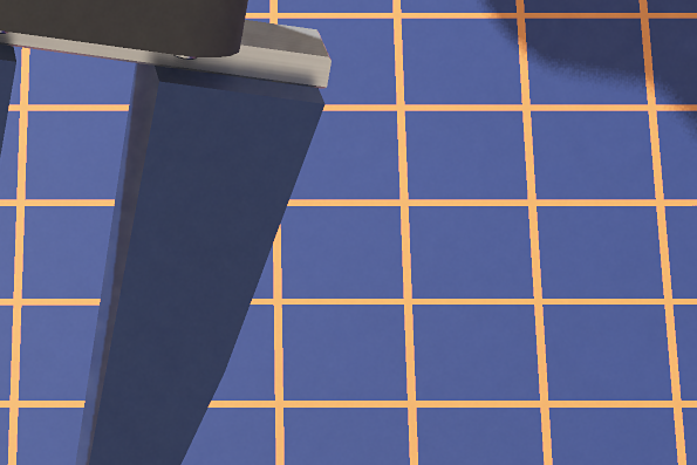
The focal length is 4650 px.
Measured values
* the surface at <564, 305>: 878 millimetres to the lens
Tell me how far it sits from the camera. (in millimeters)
878
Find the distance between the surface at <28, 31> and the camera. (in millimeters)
617
